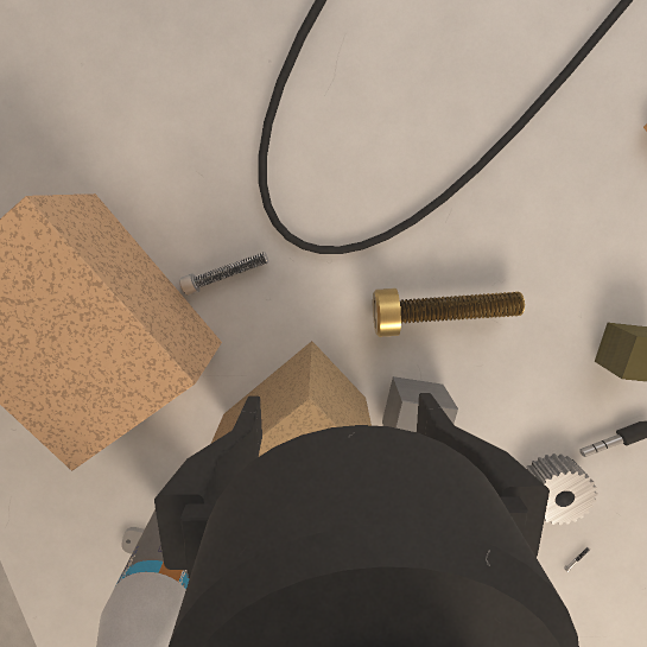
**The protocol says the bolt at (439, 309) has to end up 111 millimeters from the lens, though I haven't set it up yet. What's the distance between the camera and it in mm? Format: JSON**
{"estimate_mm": 264}

